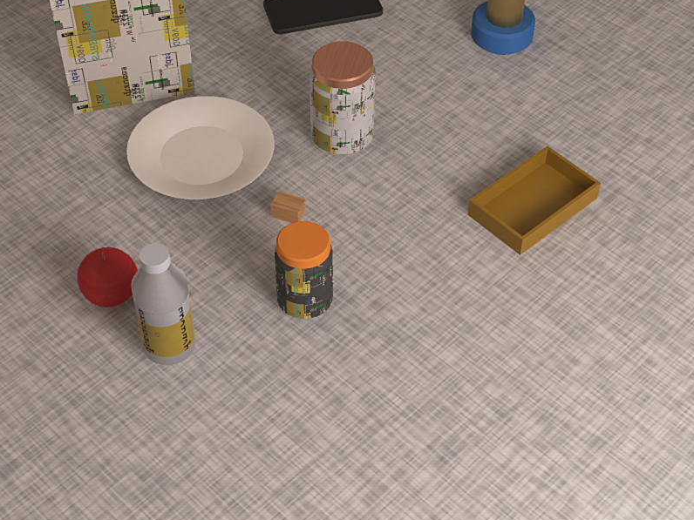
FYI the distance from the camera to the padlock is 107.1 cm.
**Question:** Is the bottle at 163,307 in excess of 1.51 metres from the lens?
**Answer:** Nope.

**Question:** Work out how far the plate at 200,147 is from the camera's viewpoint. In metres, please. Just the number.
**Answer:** 1.54

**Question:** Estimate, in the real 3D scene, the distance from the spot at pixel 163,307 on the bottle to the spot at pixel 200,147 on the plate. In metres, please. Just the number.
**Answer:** 0.34

